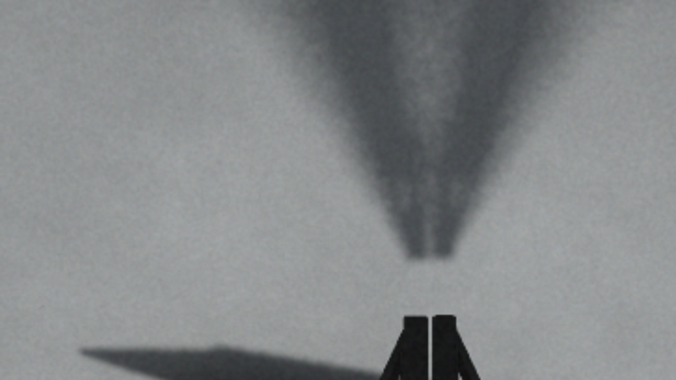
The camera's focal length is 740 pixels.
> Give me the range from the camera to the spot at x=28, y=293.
about 190 millimeters
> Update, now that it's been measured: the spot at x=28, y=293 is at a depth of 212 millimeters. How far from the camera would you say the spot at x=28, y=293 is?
212 millimeters
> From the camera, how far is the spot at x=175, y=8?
about 173 millimeters
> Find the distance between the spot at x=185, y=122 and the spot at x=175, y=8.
about 27 millimeters
